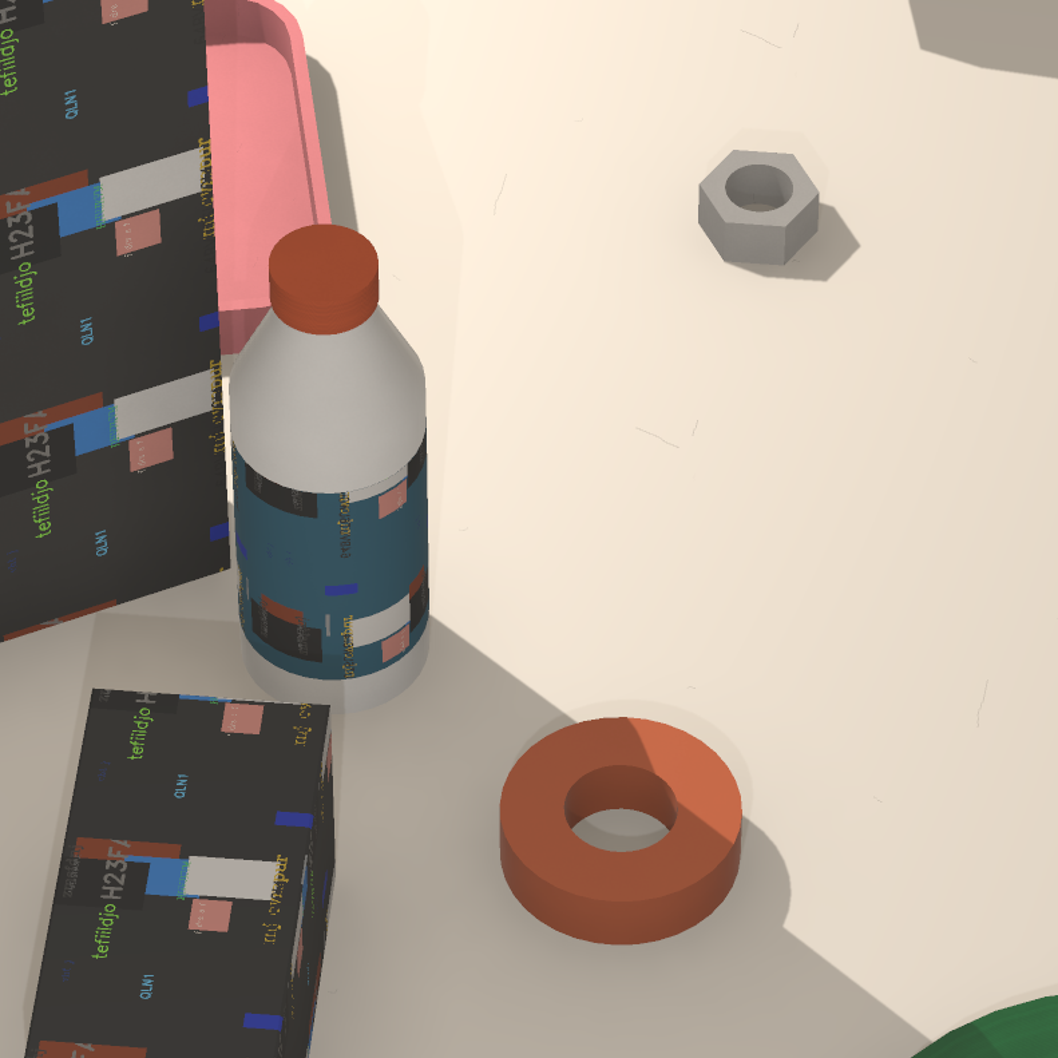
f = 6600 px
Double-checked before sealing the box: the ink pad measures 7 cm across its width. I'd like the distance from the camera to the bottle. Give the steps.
True size ≈ 5.4 cm
Edge pixels: (233, 472), (425, 465)
Size in the image = √((425 − 233)² + (472 − 465)²) = 192 px
Distance from the camera = focal length × true size / size in the image = 6600 × 5.4 / 192 = 185.6 cm
